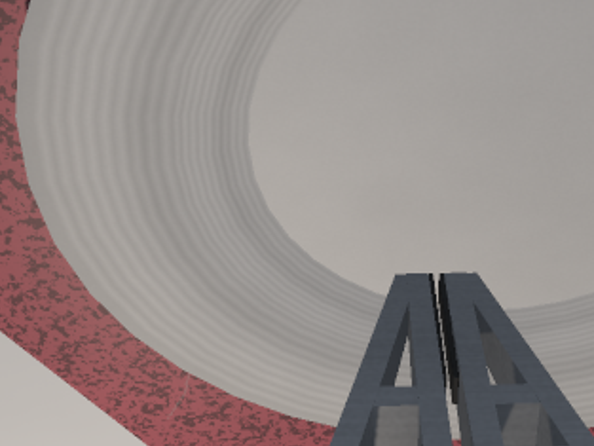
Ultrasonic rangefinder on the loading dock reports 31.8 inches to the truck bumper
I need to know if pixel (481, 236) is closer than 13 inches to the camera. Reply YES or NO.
YES
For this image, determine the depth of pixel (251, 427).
approximately 10.9 inches
